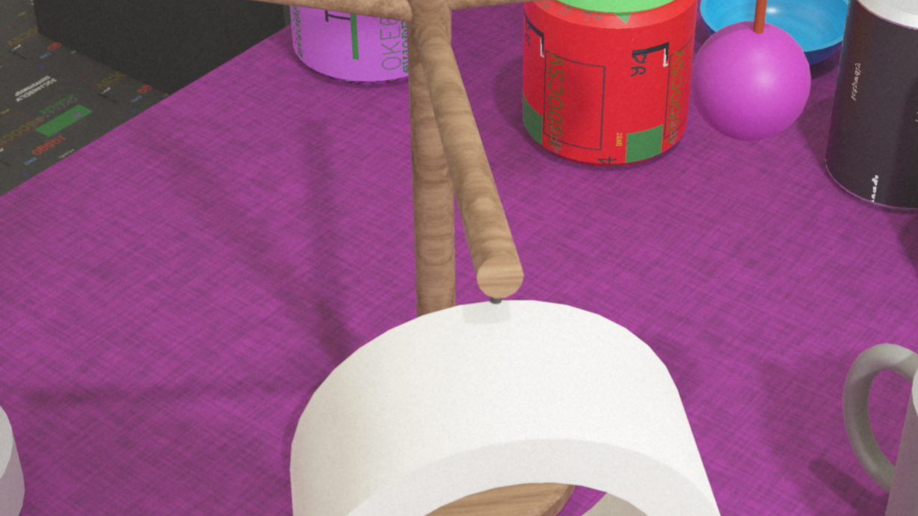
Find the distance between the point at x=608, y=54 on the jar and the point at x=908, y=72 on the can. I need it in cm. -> 14.2 cm
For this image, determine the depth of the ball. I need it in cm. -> 57.7 cm
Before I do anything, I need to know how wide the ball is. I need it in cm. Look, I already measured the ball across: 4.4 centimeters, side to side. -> 4.4 cm
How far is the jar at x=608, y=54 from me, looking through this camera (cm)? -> 85.3 cm
